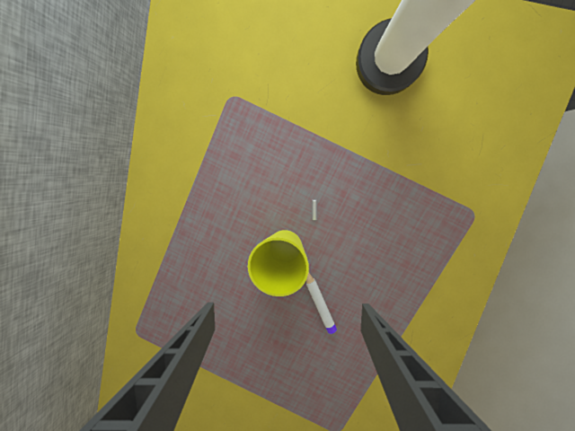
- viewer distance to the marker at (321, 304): 16.6 in
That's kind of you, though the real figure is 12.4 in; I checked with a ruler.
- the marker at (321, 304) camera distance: 12.4 in
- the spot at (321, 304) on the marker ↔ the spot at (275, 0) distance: 13.1 in
